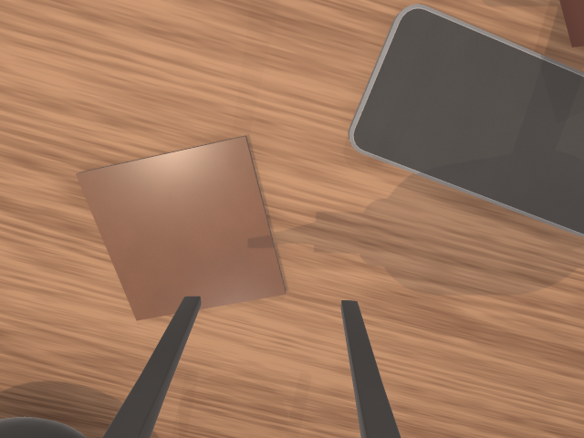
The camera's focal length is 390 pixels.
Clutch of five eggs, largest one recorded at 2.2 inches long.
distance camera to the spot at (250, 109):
8 inches
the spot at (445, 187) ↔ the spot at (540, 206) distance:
2 inches
